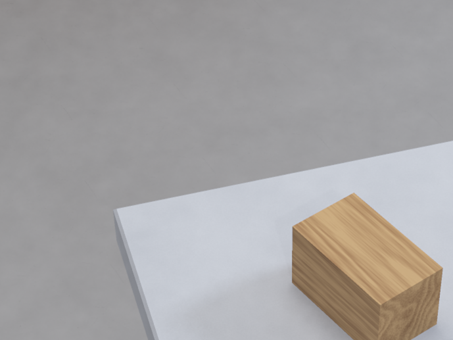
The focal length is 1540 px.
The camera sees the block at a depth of 833 mm.
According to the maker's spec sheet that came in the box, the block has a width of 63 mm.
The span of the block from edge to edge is 63 mm.
